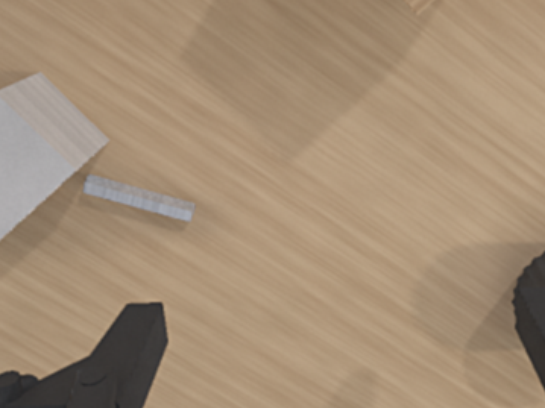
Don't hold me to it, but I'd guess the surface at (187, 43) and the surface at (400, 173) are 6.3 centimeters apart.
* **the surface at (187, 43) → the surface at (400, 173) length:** 6.9 centimeters.
